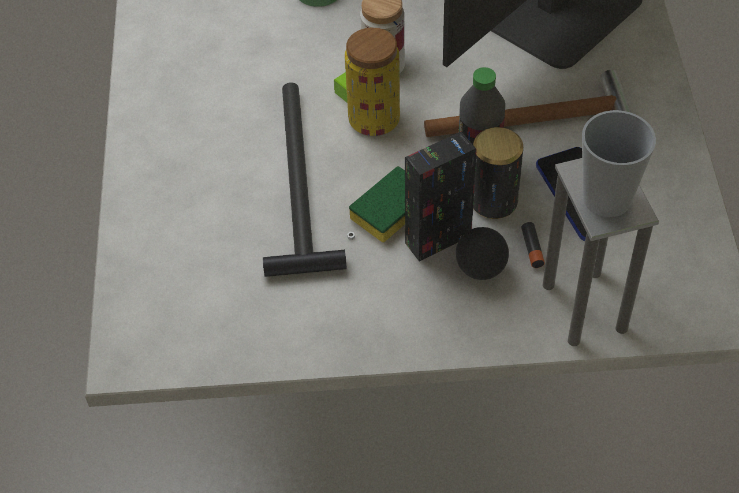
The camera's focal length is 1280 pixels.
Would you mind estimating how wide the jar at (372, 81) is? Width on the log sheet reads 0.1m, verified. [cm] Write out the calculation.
True size ≈ 10.0 cm (as stated)
Answer: 10.0 cm
